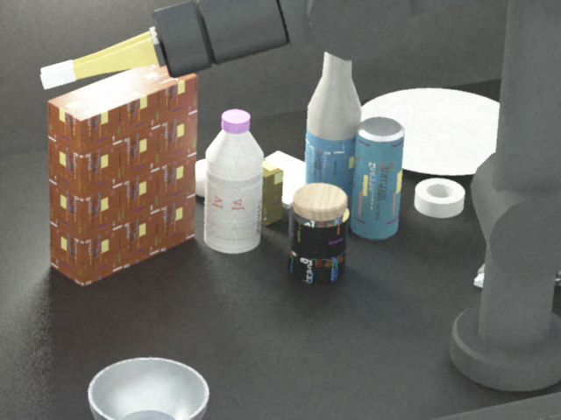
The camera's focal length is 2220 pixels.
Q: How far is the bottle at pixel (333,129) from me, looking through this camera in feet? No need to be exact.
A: 8
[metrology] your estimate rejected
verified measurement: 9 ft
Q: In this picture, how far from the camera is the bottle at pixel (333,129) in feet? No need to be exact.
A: 9
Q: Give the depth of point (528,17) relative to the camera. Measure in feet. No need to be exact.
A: 8
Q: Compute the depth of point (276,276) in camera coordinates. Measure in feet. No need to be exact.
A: 9
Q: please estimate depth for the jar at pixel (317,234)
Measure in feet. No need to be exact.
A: 9
